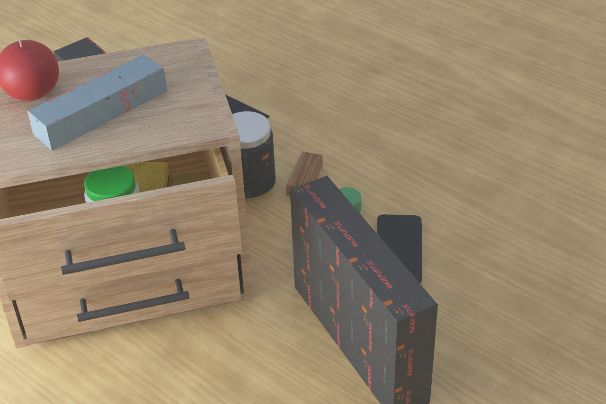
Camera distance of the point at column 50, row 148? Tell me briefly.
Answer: Around 1.36 m.
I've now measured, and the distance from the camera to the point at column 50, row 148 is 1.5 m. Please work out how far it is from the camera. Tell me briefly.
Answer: 1.5 m.
